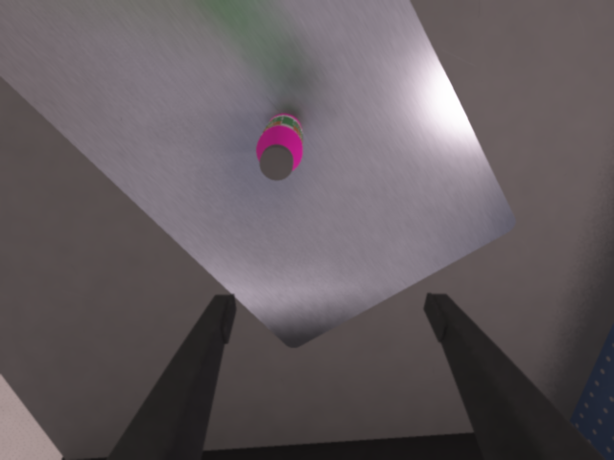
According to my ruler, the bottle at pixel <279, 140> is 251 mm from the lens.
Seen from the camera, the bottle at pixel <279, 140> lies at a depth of 251 mm.
